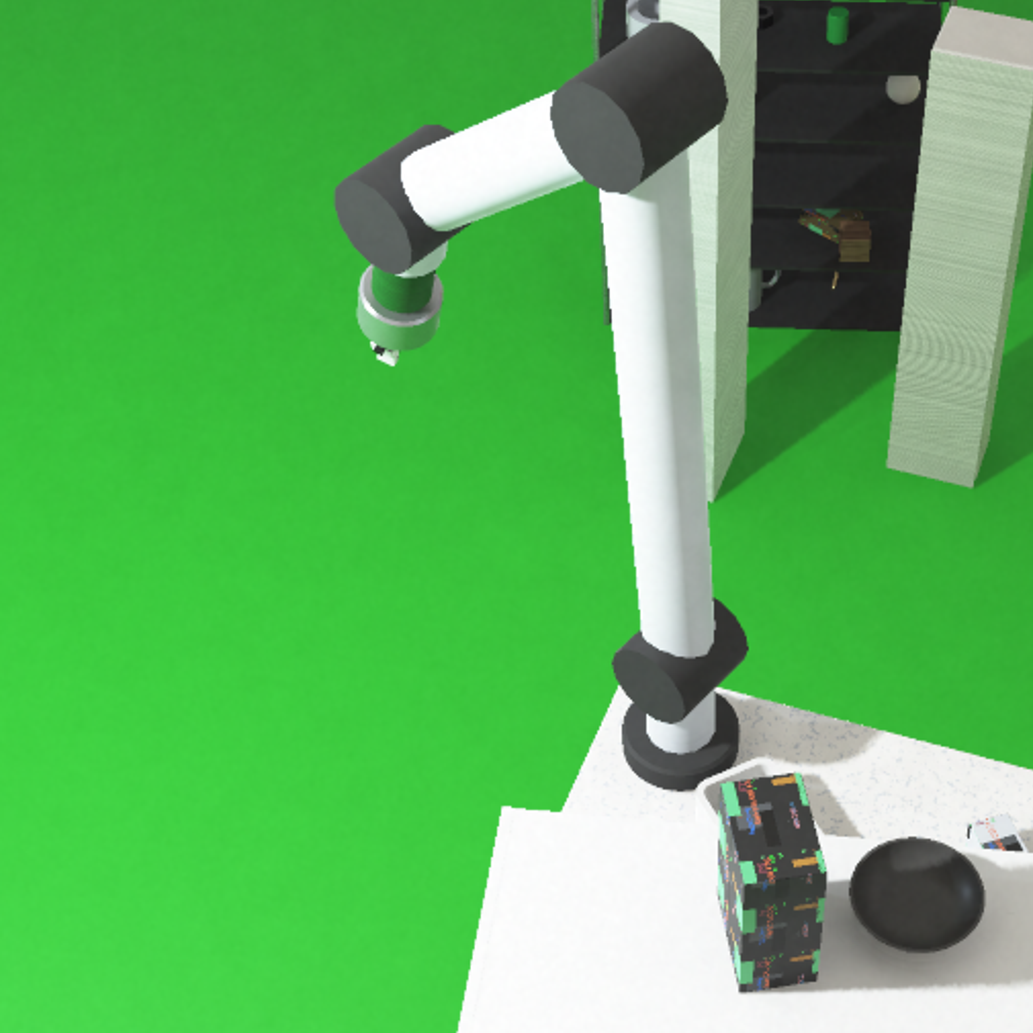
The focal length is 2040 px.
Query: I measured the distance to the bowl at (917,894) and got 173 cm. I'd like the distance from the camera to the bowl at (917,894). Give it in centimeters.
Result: 173 cm.
